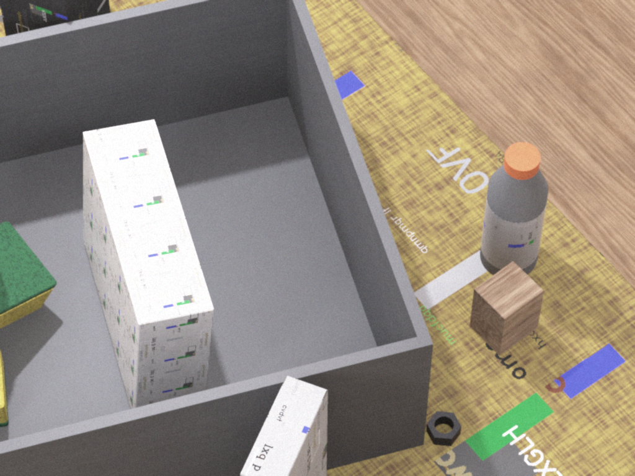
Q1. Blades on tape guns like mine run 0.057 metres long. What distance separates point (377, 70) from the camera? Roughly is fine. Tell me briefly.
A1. 2.1 metres or so.

